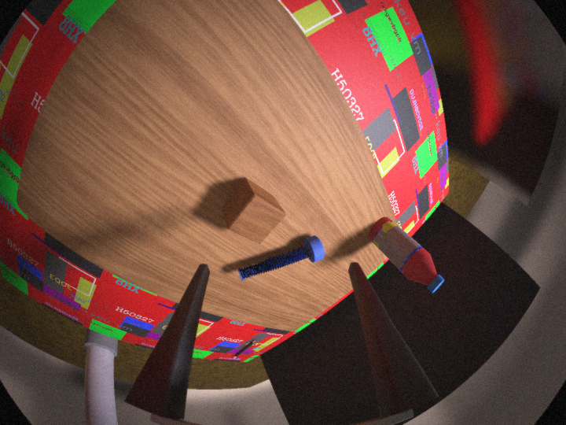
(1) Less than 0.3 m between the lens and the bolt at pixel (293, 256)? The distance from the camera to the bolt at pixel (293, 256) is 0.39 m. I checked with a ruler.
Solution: no
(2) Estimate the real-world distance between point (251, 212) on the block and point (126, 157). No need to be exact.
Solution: 0.2 m
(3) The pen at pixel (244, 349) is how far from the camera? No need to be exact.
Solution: 0.64 m
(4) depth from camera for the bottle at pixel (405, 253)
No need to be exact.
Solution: 0.41 m
